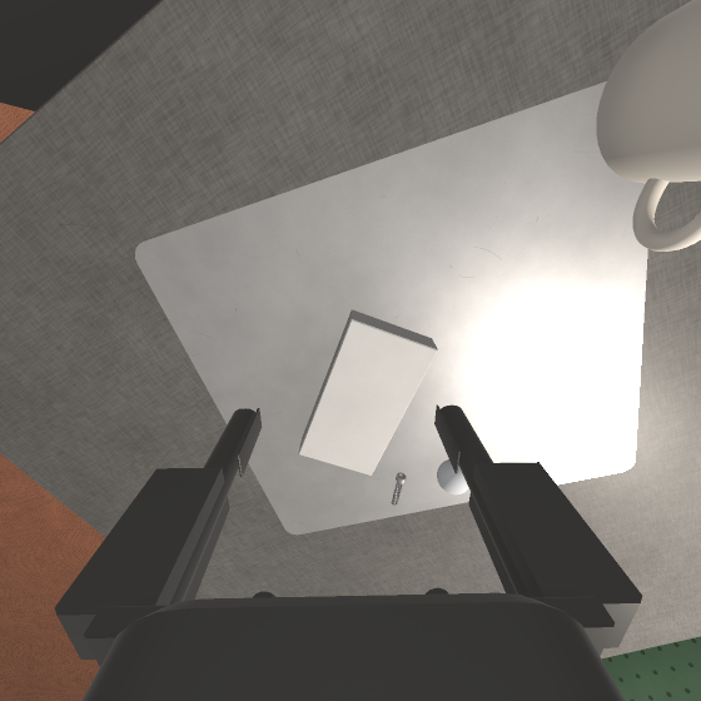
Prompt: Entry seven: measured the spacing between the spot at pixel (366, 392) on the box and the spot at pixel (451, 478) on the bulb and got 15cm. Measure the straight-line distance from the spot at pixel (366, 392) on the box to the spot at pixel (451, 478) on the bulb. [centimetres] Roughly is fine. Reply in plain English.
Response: From the spot at pixel (366, 392) on the box to the spot at pixel (451, 478) on the bulb it is 15cm.

